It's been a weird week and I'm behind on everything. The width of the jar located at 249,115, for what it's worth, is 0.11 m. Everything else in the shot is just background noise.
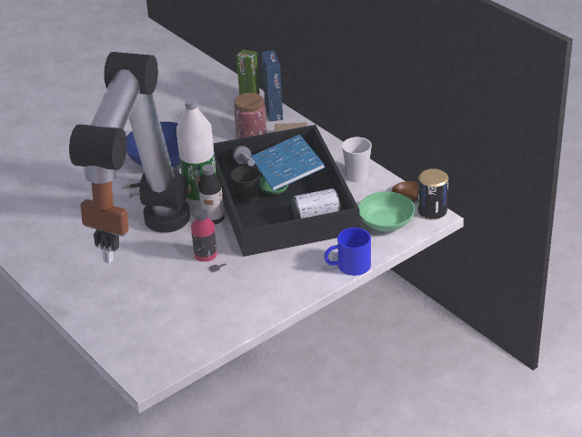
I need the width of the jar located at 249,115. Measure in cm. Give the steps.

True span: about 11.0 cm (given)
So the width is 11.0 cm.
